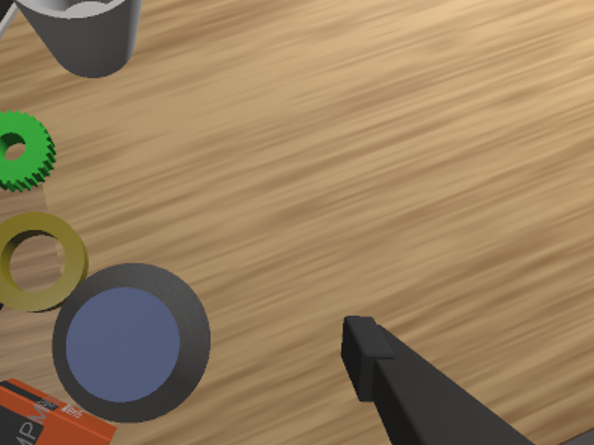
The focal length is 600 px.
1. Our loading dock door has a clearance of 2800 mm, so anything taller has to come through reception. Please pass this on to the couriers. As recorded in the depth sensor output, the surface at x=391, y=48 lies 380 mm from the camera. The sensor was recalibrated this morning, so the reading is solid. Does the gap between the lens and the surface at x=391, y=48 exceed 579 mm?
no
